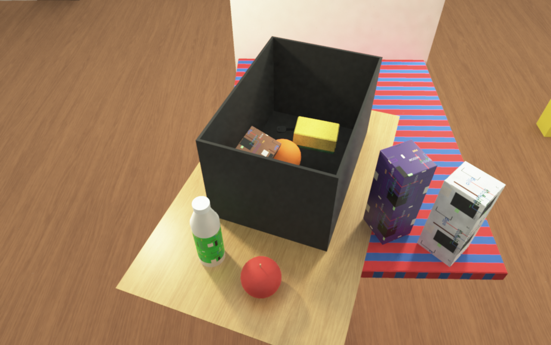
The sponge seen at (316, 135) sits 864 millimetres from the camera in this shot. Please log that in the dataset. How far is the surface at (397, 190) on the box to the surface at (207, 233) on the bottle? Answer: 332 millimetres
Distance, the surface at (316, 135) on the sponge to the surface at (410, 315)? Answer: 925 millimetres
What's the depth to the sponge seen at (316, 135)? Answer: 864 millimetres
